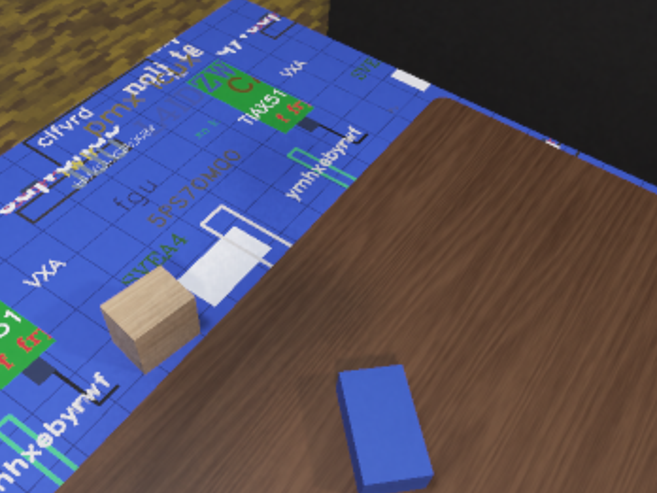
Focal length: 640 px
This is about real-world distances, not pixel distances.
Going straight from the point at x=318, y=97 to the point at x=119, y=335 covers 11.3 inches.
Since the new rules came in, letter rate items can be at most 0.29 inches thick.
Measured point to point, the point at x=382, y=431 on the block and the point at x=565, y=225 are 9.3 inches apart.
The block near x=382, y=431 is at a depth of 13.5 inches.
